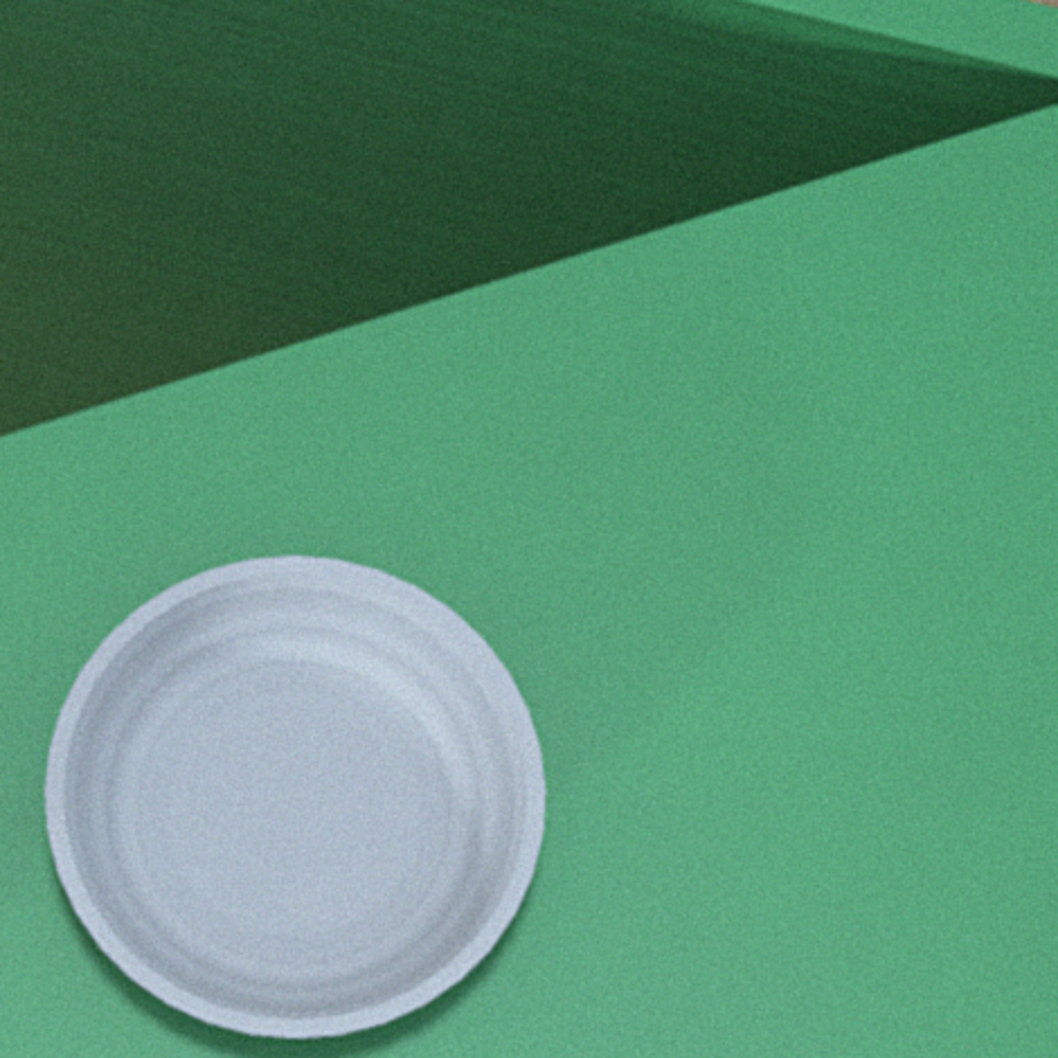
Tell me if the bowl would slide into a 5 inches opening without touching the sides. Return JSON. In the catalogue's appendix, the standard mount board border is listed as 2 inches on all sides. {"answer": true}
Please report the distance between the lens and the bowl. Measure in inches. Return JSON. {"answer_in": 22}
